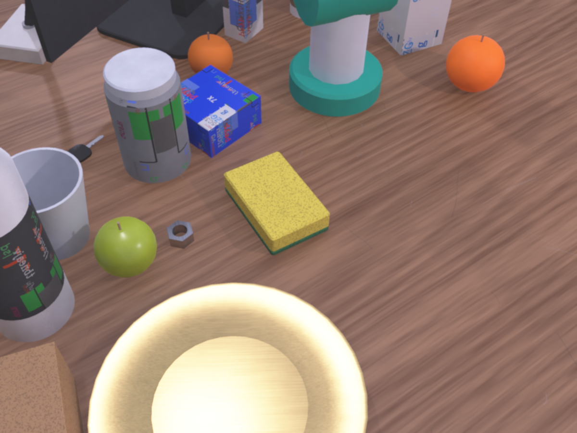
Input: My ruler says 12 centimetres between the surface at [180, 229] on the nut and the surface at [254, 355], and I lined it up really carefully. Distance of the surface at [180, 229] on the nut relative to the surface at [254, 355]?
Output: 12 centimetres
